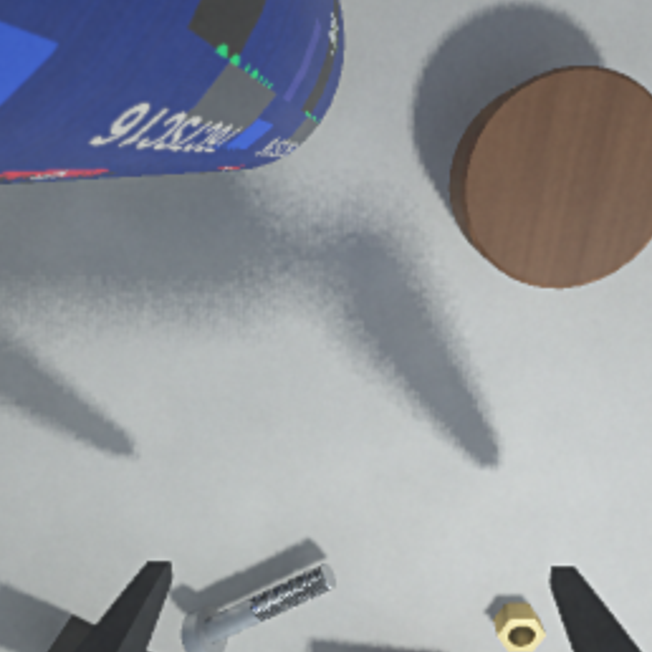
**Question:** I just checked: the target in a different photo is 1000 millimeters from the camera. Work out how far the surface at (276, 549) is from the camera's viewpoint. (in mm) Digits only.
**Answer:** 165

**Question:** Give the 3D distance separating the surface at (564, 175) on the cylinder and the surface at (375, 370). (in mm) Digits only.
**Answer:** 66

